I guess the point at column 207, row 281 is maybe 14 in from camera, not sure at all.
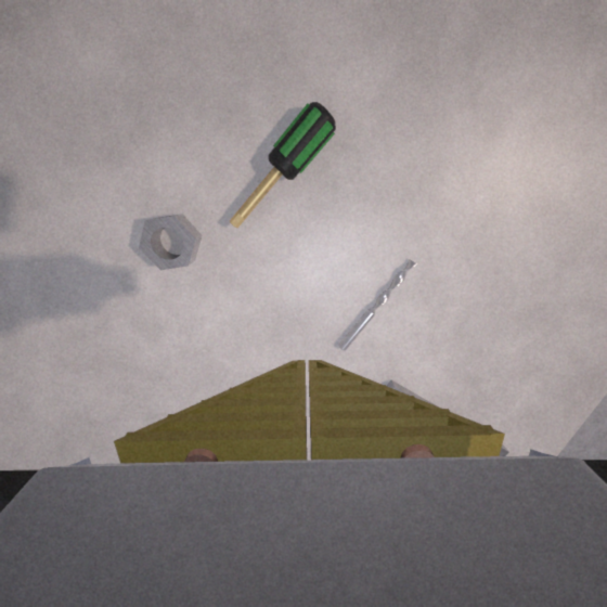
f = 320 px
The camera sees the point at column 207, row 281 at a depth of 11 in.
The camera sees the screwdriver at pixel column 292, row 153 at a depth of 9 in.
